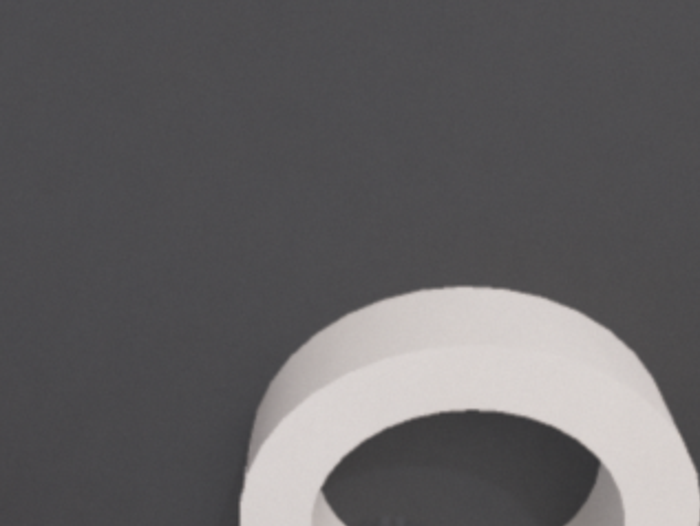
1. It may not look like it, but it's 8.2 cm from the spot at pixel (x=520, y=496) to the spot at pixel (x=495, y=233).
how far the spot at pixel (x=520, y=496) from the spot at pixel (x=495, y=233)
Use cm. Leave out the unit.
8.2
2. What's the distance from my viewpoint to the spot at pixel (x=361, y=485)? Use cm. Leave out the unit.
24.9
